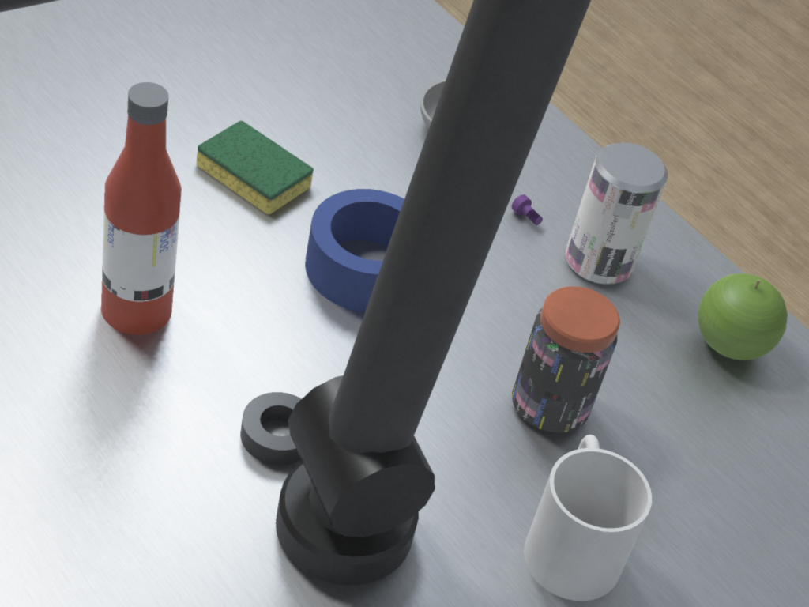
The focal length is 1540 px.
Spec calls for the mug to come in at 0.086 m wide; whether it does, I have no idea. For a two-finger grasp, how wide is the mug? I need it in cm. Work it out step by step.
Depth ≈ 113.6 cm
Edges: (541, 500), (634, 542)
Size in pixels = √((634 - 541)² + (542 - 500)²) = 102 px
Real size = depth × size in pixels / focal length = 113.6 × 102 / 1540 = 7.5 cm
